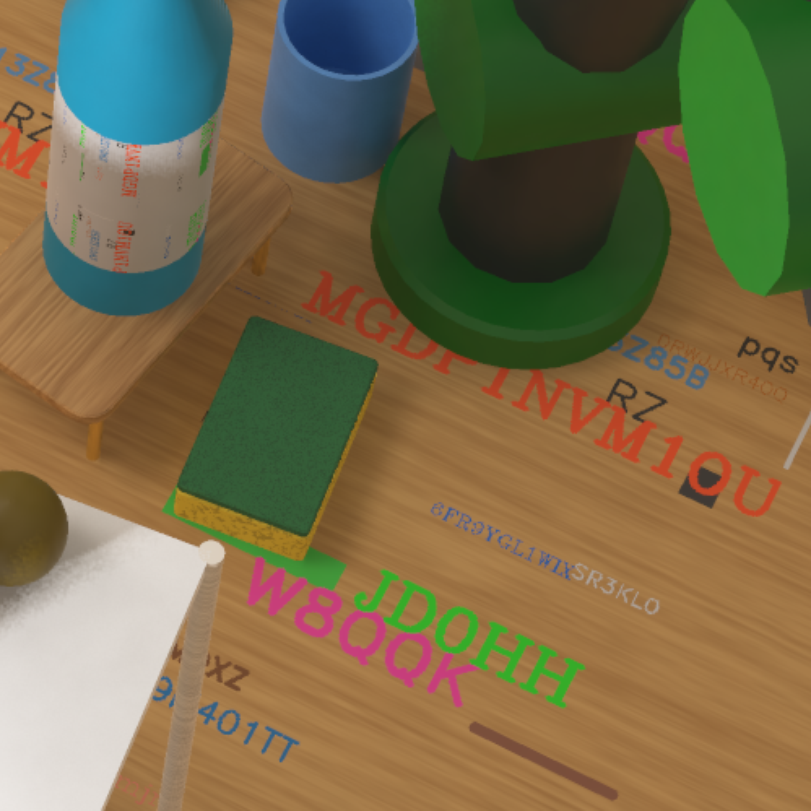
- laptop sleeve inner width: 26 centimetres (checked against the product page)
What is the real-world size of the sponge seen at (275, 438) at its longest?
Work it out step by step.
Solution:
Distance from the camera ~ 206.4 cm
Opposite edges: (234, 535), (316, 338)
Size in pixels = sqrt((316 - 234)**2 + (535 - 338)**2) = 213 px
Focal length ~ 4370 px
Physical size = distance from the camera * size in pixels / focal length = 206.4 * 213 / 4370 = 10.1 cm
